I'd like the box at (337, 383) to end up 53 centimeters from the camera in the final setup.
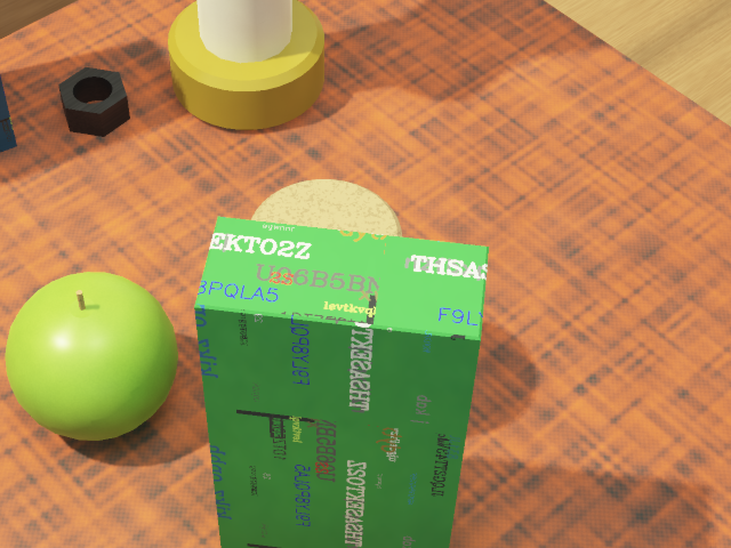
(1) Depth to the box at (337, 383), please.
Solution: 46.3 centimeters.
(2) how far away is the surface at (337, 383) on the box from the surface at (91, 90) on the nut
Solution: 32.7 centimeters.
